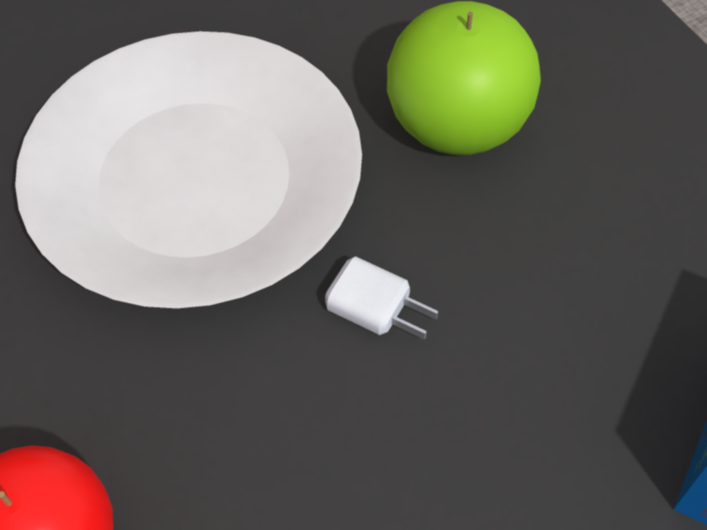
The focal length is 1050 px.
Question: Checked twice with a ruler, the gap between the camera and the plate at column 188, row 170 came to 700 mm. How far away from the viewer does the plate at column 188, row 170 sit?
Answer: 700 mm

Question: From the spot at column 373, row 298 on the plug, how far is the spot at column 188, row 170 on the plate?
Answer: 164 mm

